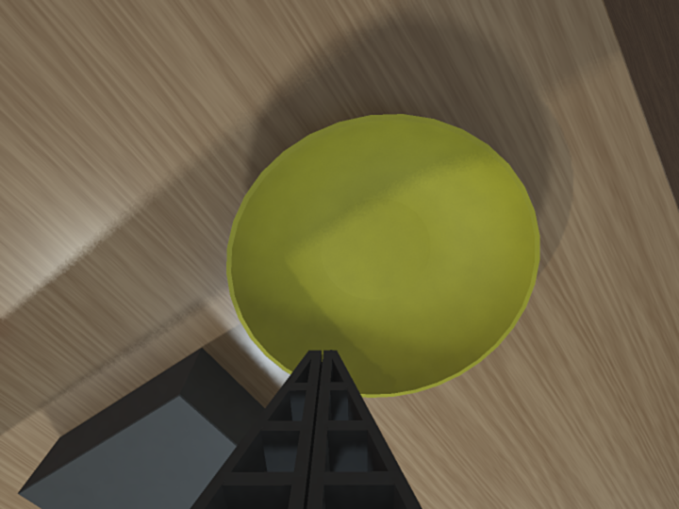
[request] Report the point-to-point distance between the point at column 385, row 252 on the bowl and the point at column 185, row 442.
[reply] Close to 204mm.
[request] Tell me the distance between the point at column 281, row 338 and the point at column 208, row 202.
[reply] That's roughly 109mm.
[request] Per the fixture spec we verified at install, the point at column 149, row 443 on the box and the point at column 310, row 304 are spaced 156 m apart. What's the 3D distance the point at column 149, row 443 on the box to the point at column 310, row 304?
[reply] That 156 m doesn't fit this picture. I'd estimate 156mm.
